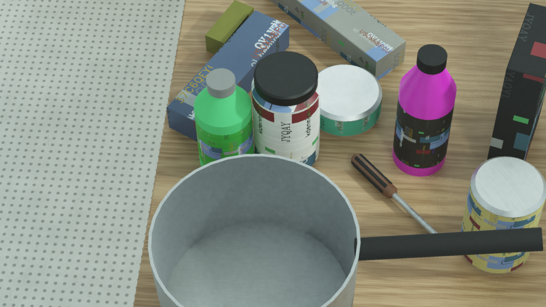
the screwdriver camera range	123.4cm
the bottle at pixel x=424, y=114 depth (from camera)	117.6cm
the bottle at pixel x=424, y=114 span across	5.7cm
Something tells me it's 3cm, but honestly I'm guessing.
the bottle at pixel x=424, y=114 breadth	5.7cm
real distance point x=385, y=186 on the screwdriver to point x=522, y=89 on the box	18.8cm
